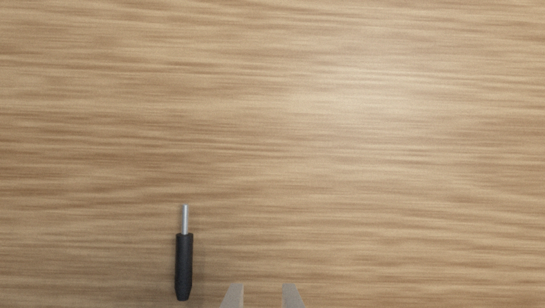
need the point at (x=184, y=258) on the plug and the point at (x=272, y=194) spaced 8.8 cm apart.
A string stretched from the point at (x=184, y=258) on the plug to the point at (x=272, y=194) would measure 6.2 cm.
